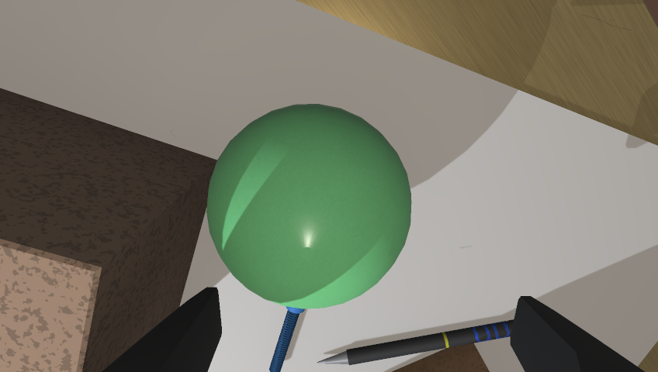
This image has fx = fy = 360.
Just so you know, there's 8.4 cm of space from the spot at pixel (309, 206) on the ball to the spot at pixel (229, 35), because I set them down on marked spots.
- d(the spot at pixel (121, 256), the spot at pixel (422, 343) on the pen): 14.6 cm
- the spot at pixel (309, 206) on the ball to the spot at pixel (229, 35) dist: 8.4 cm
